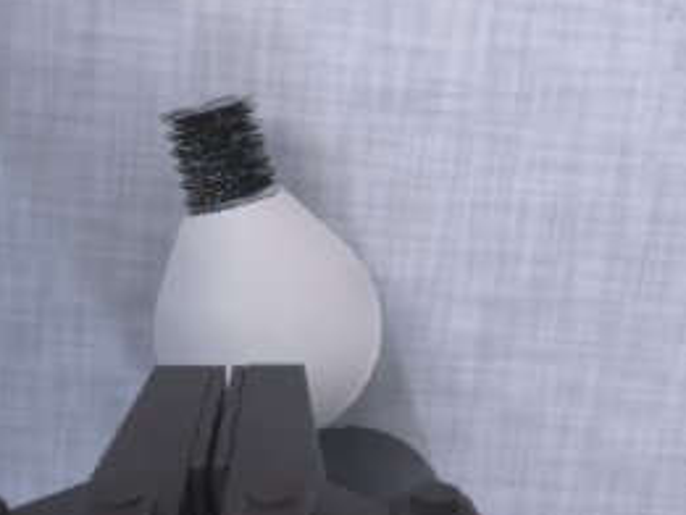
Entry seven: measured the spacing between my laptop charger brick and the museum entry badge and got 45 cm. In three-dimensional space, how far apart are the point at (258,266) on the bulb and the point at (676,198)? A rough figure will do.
About 13 cm.

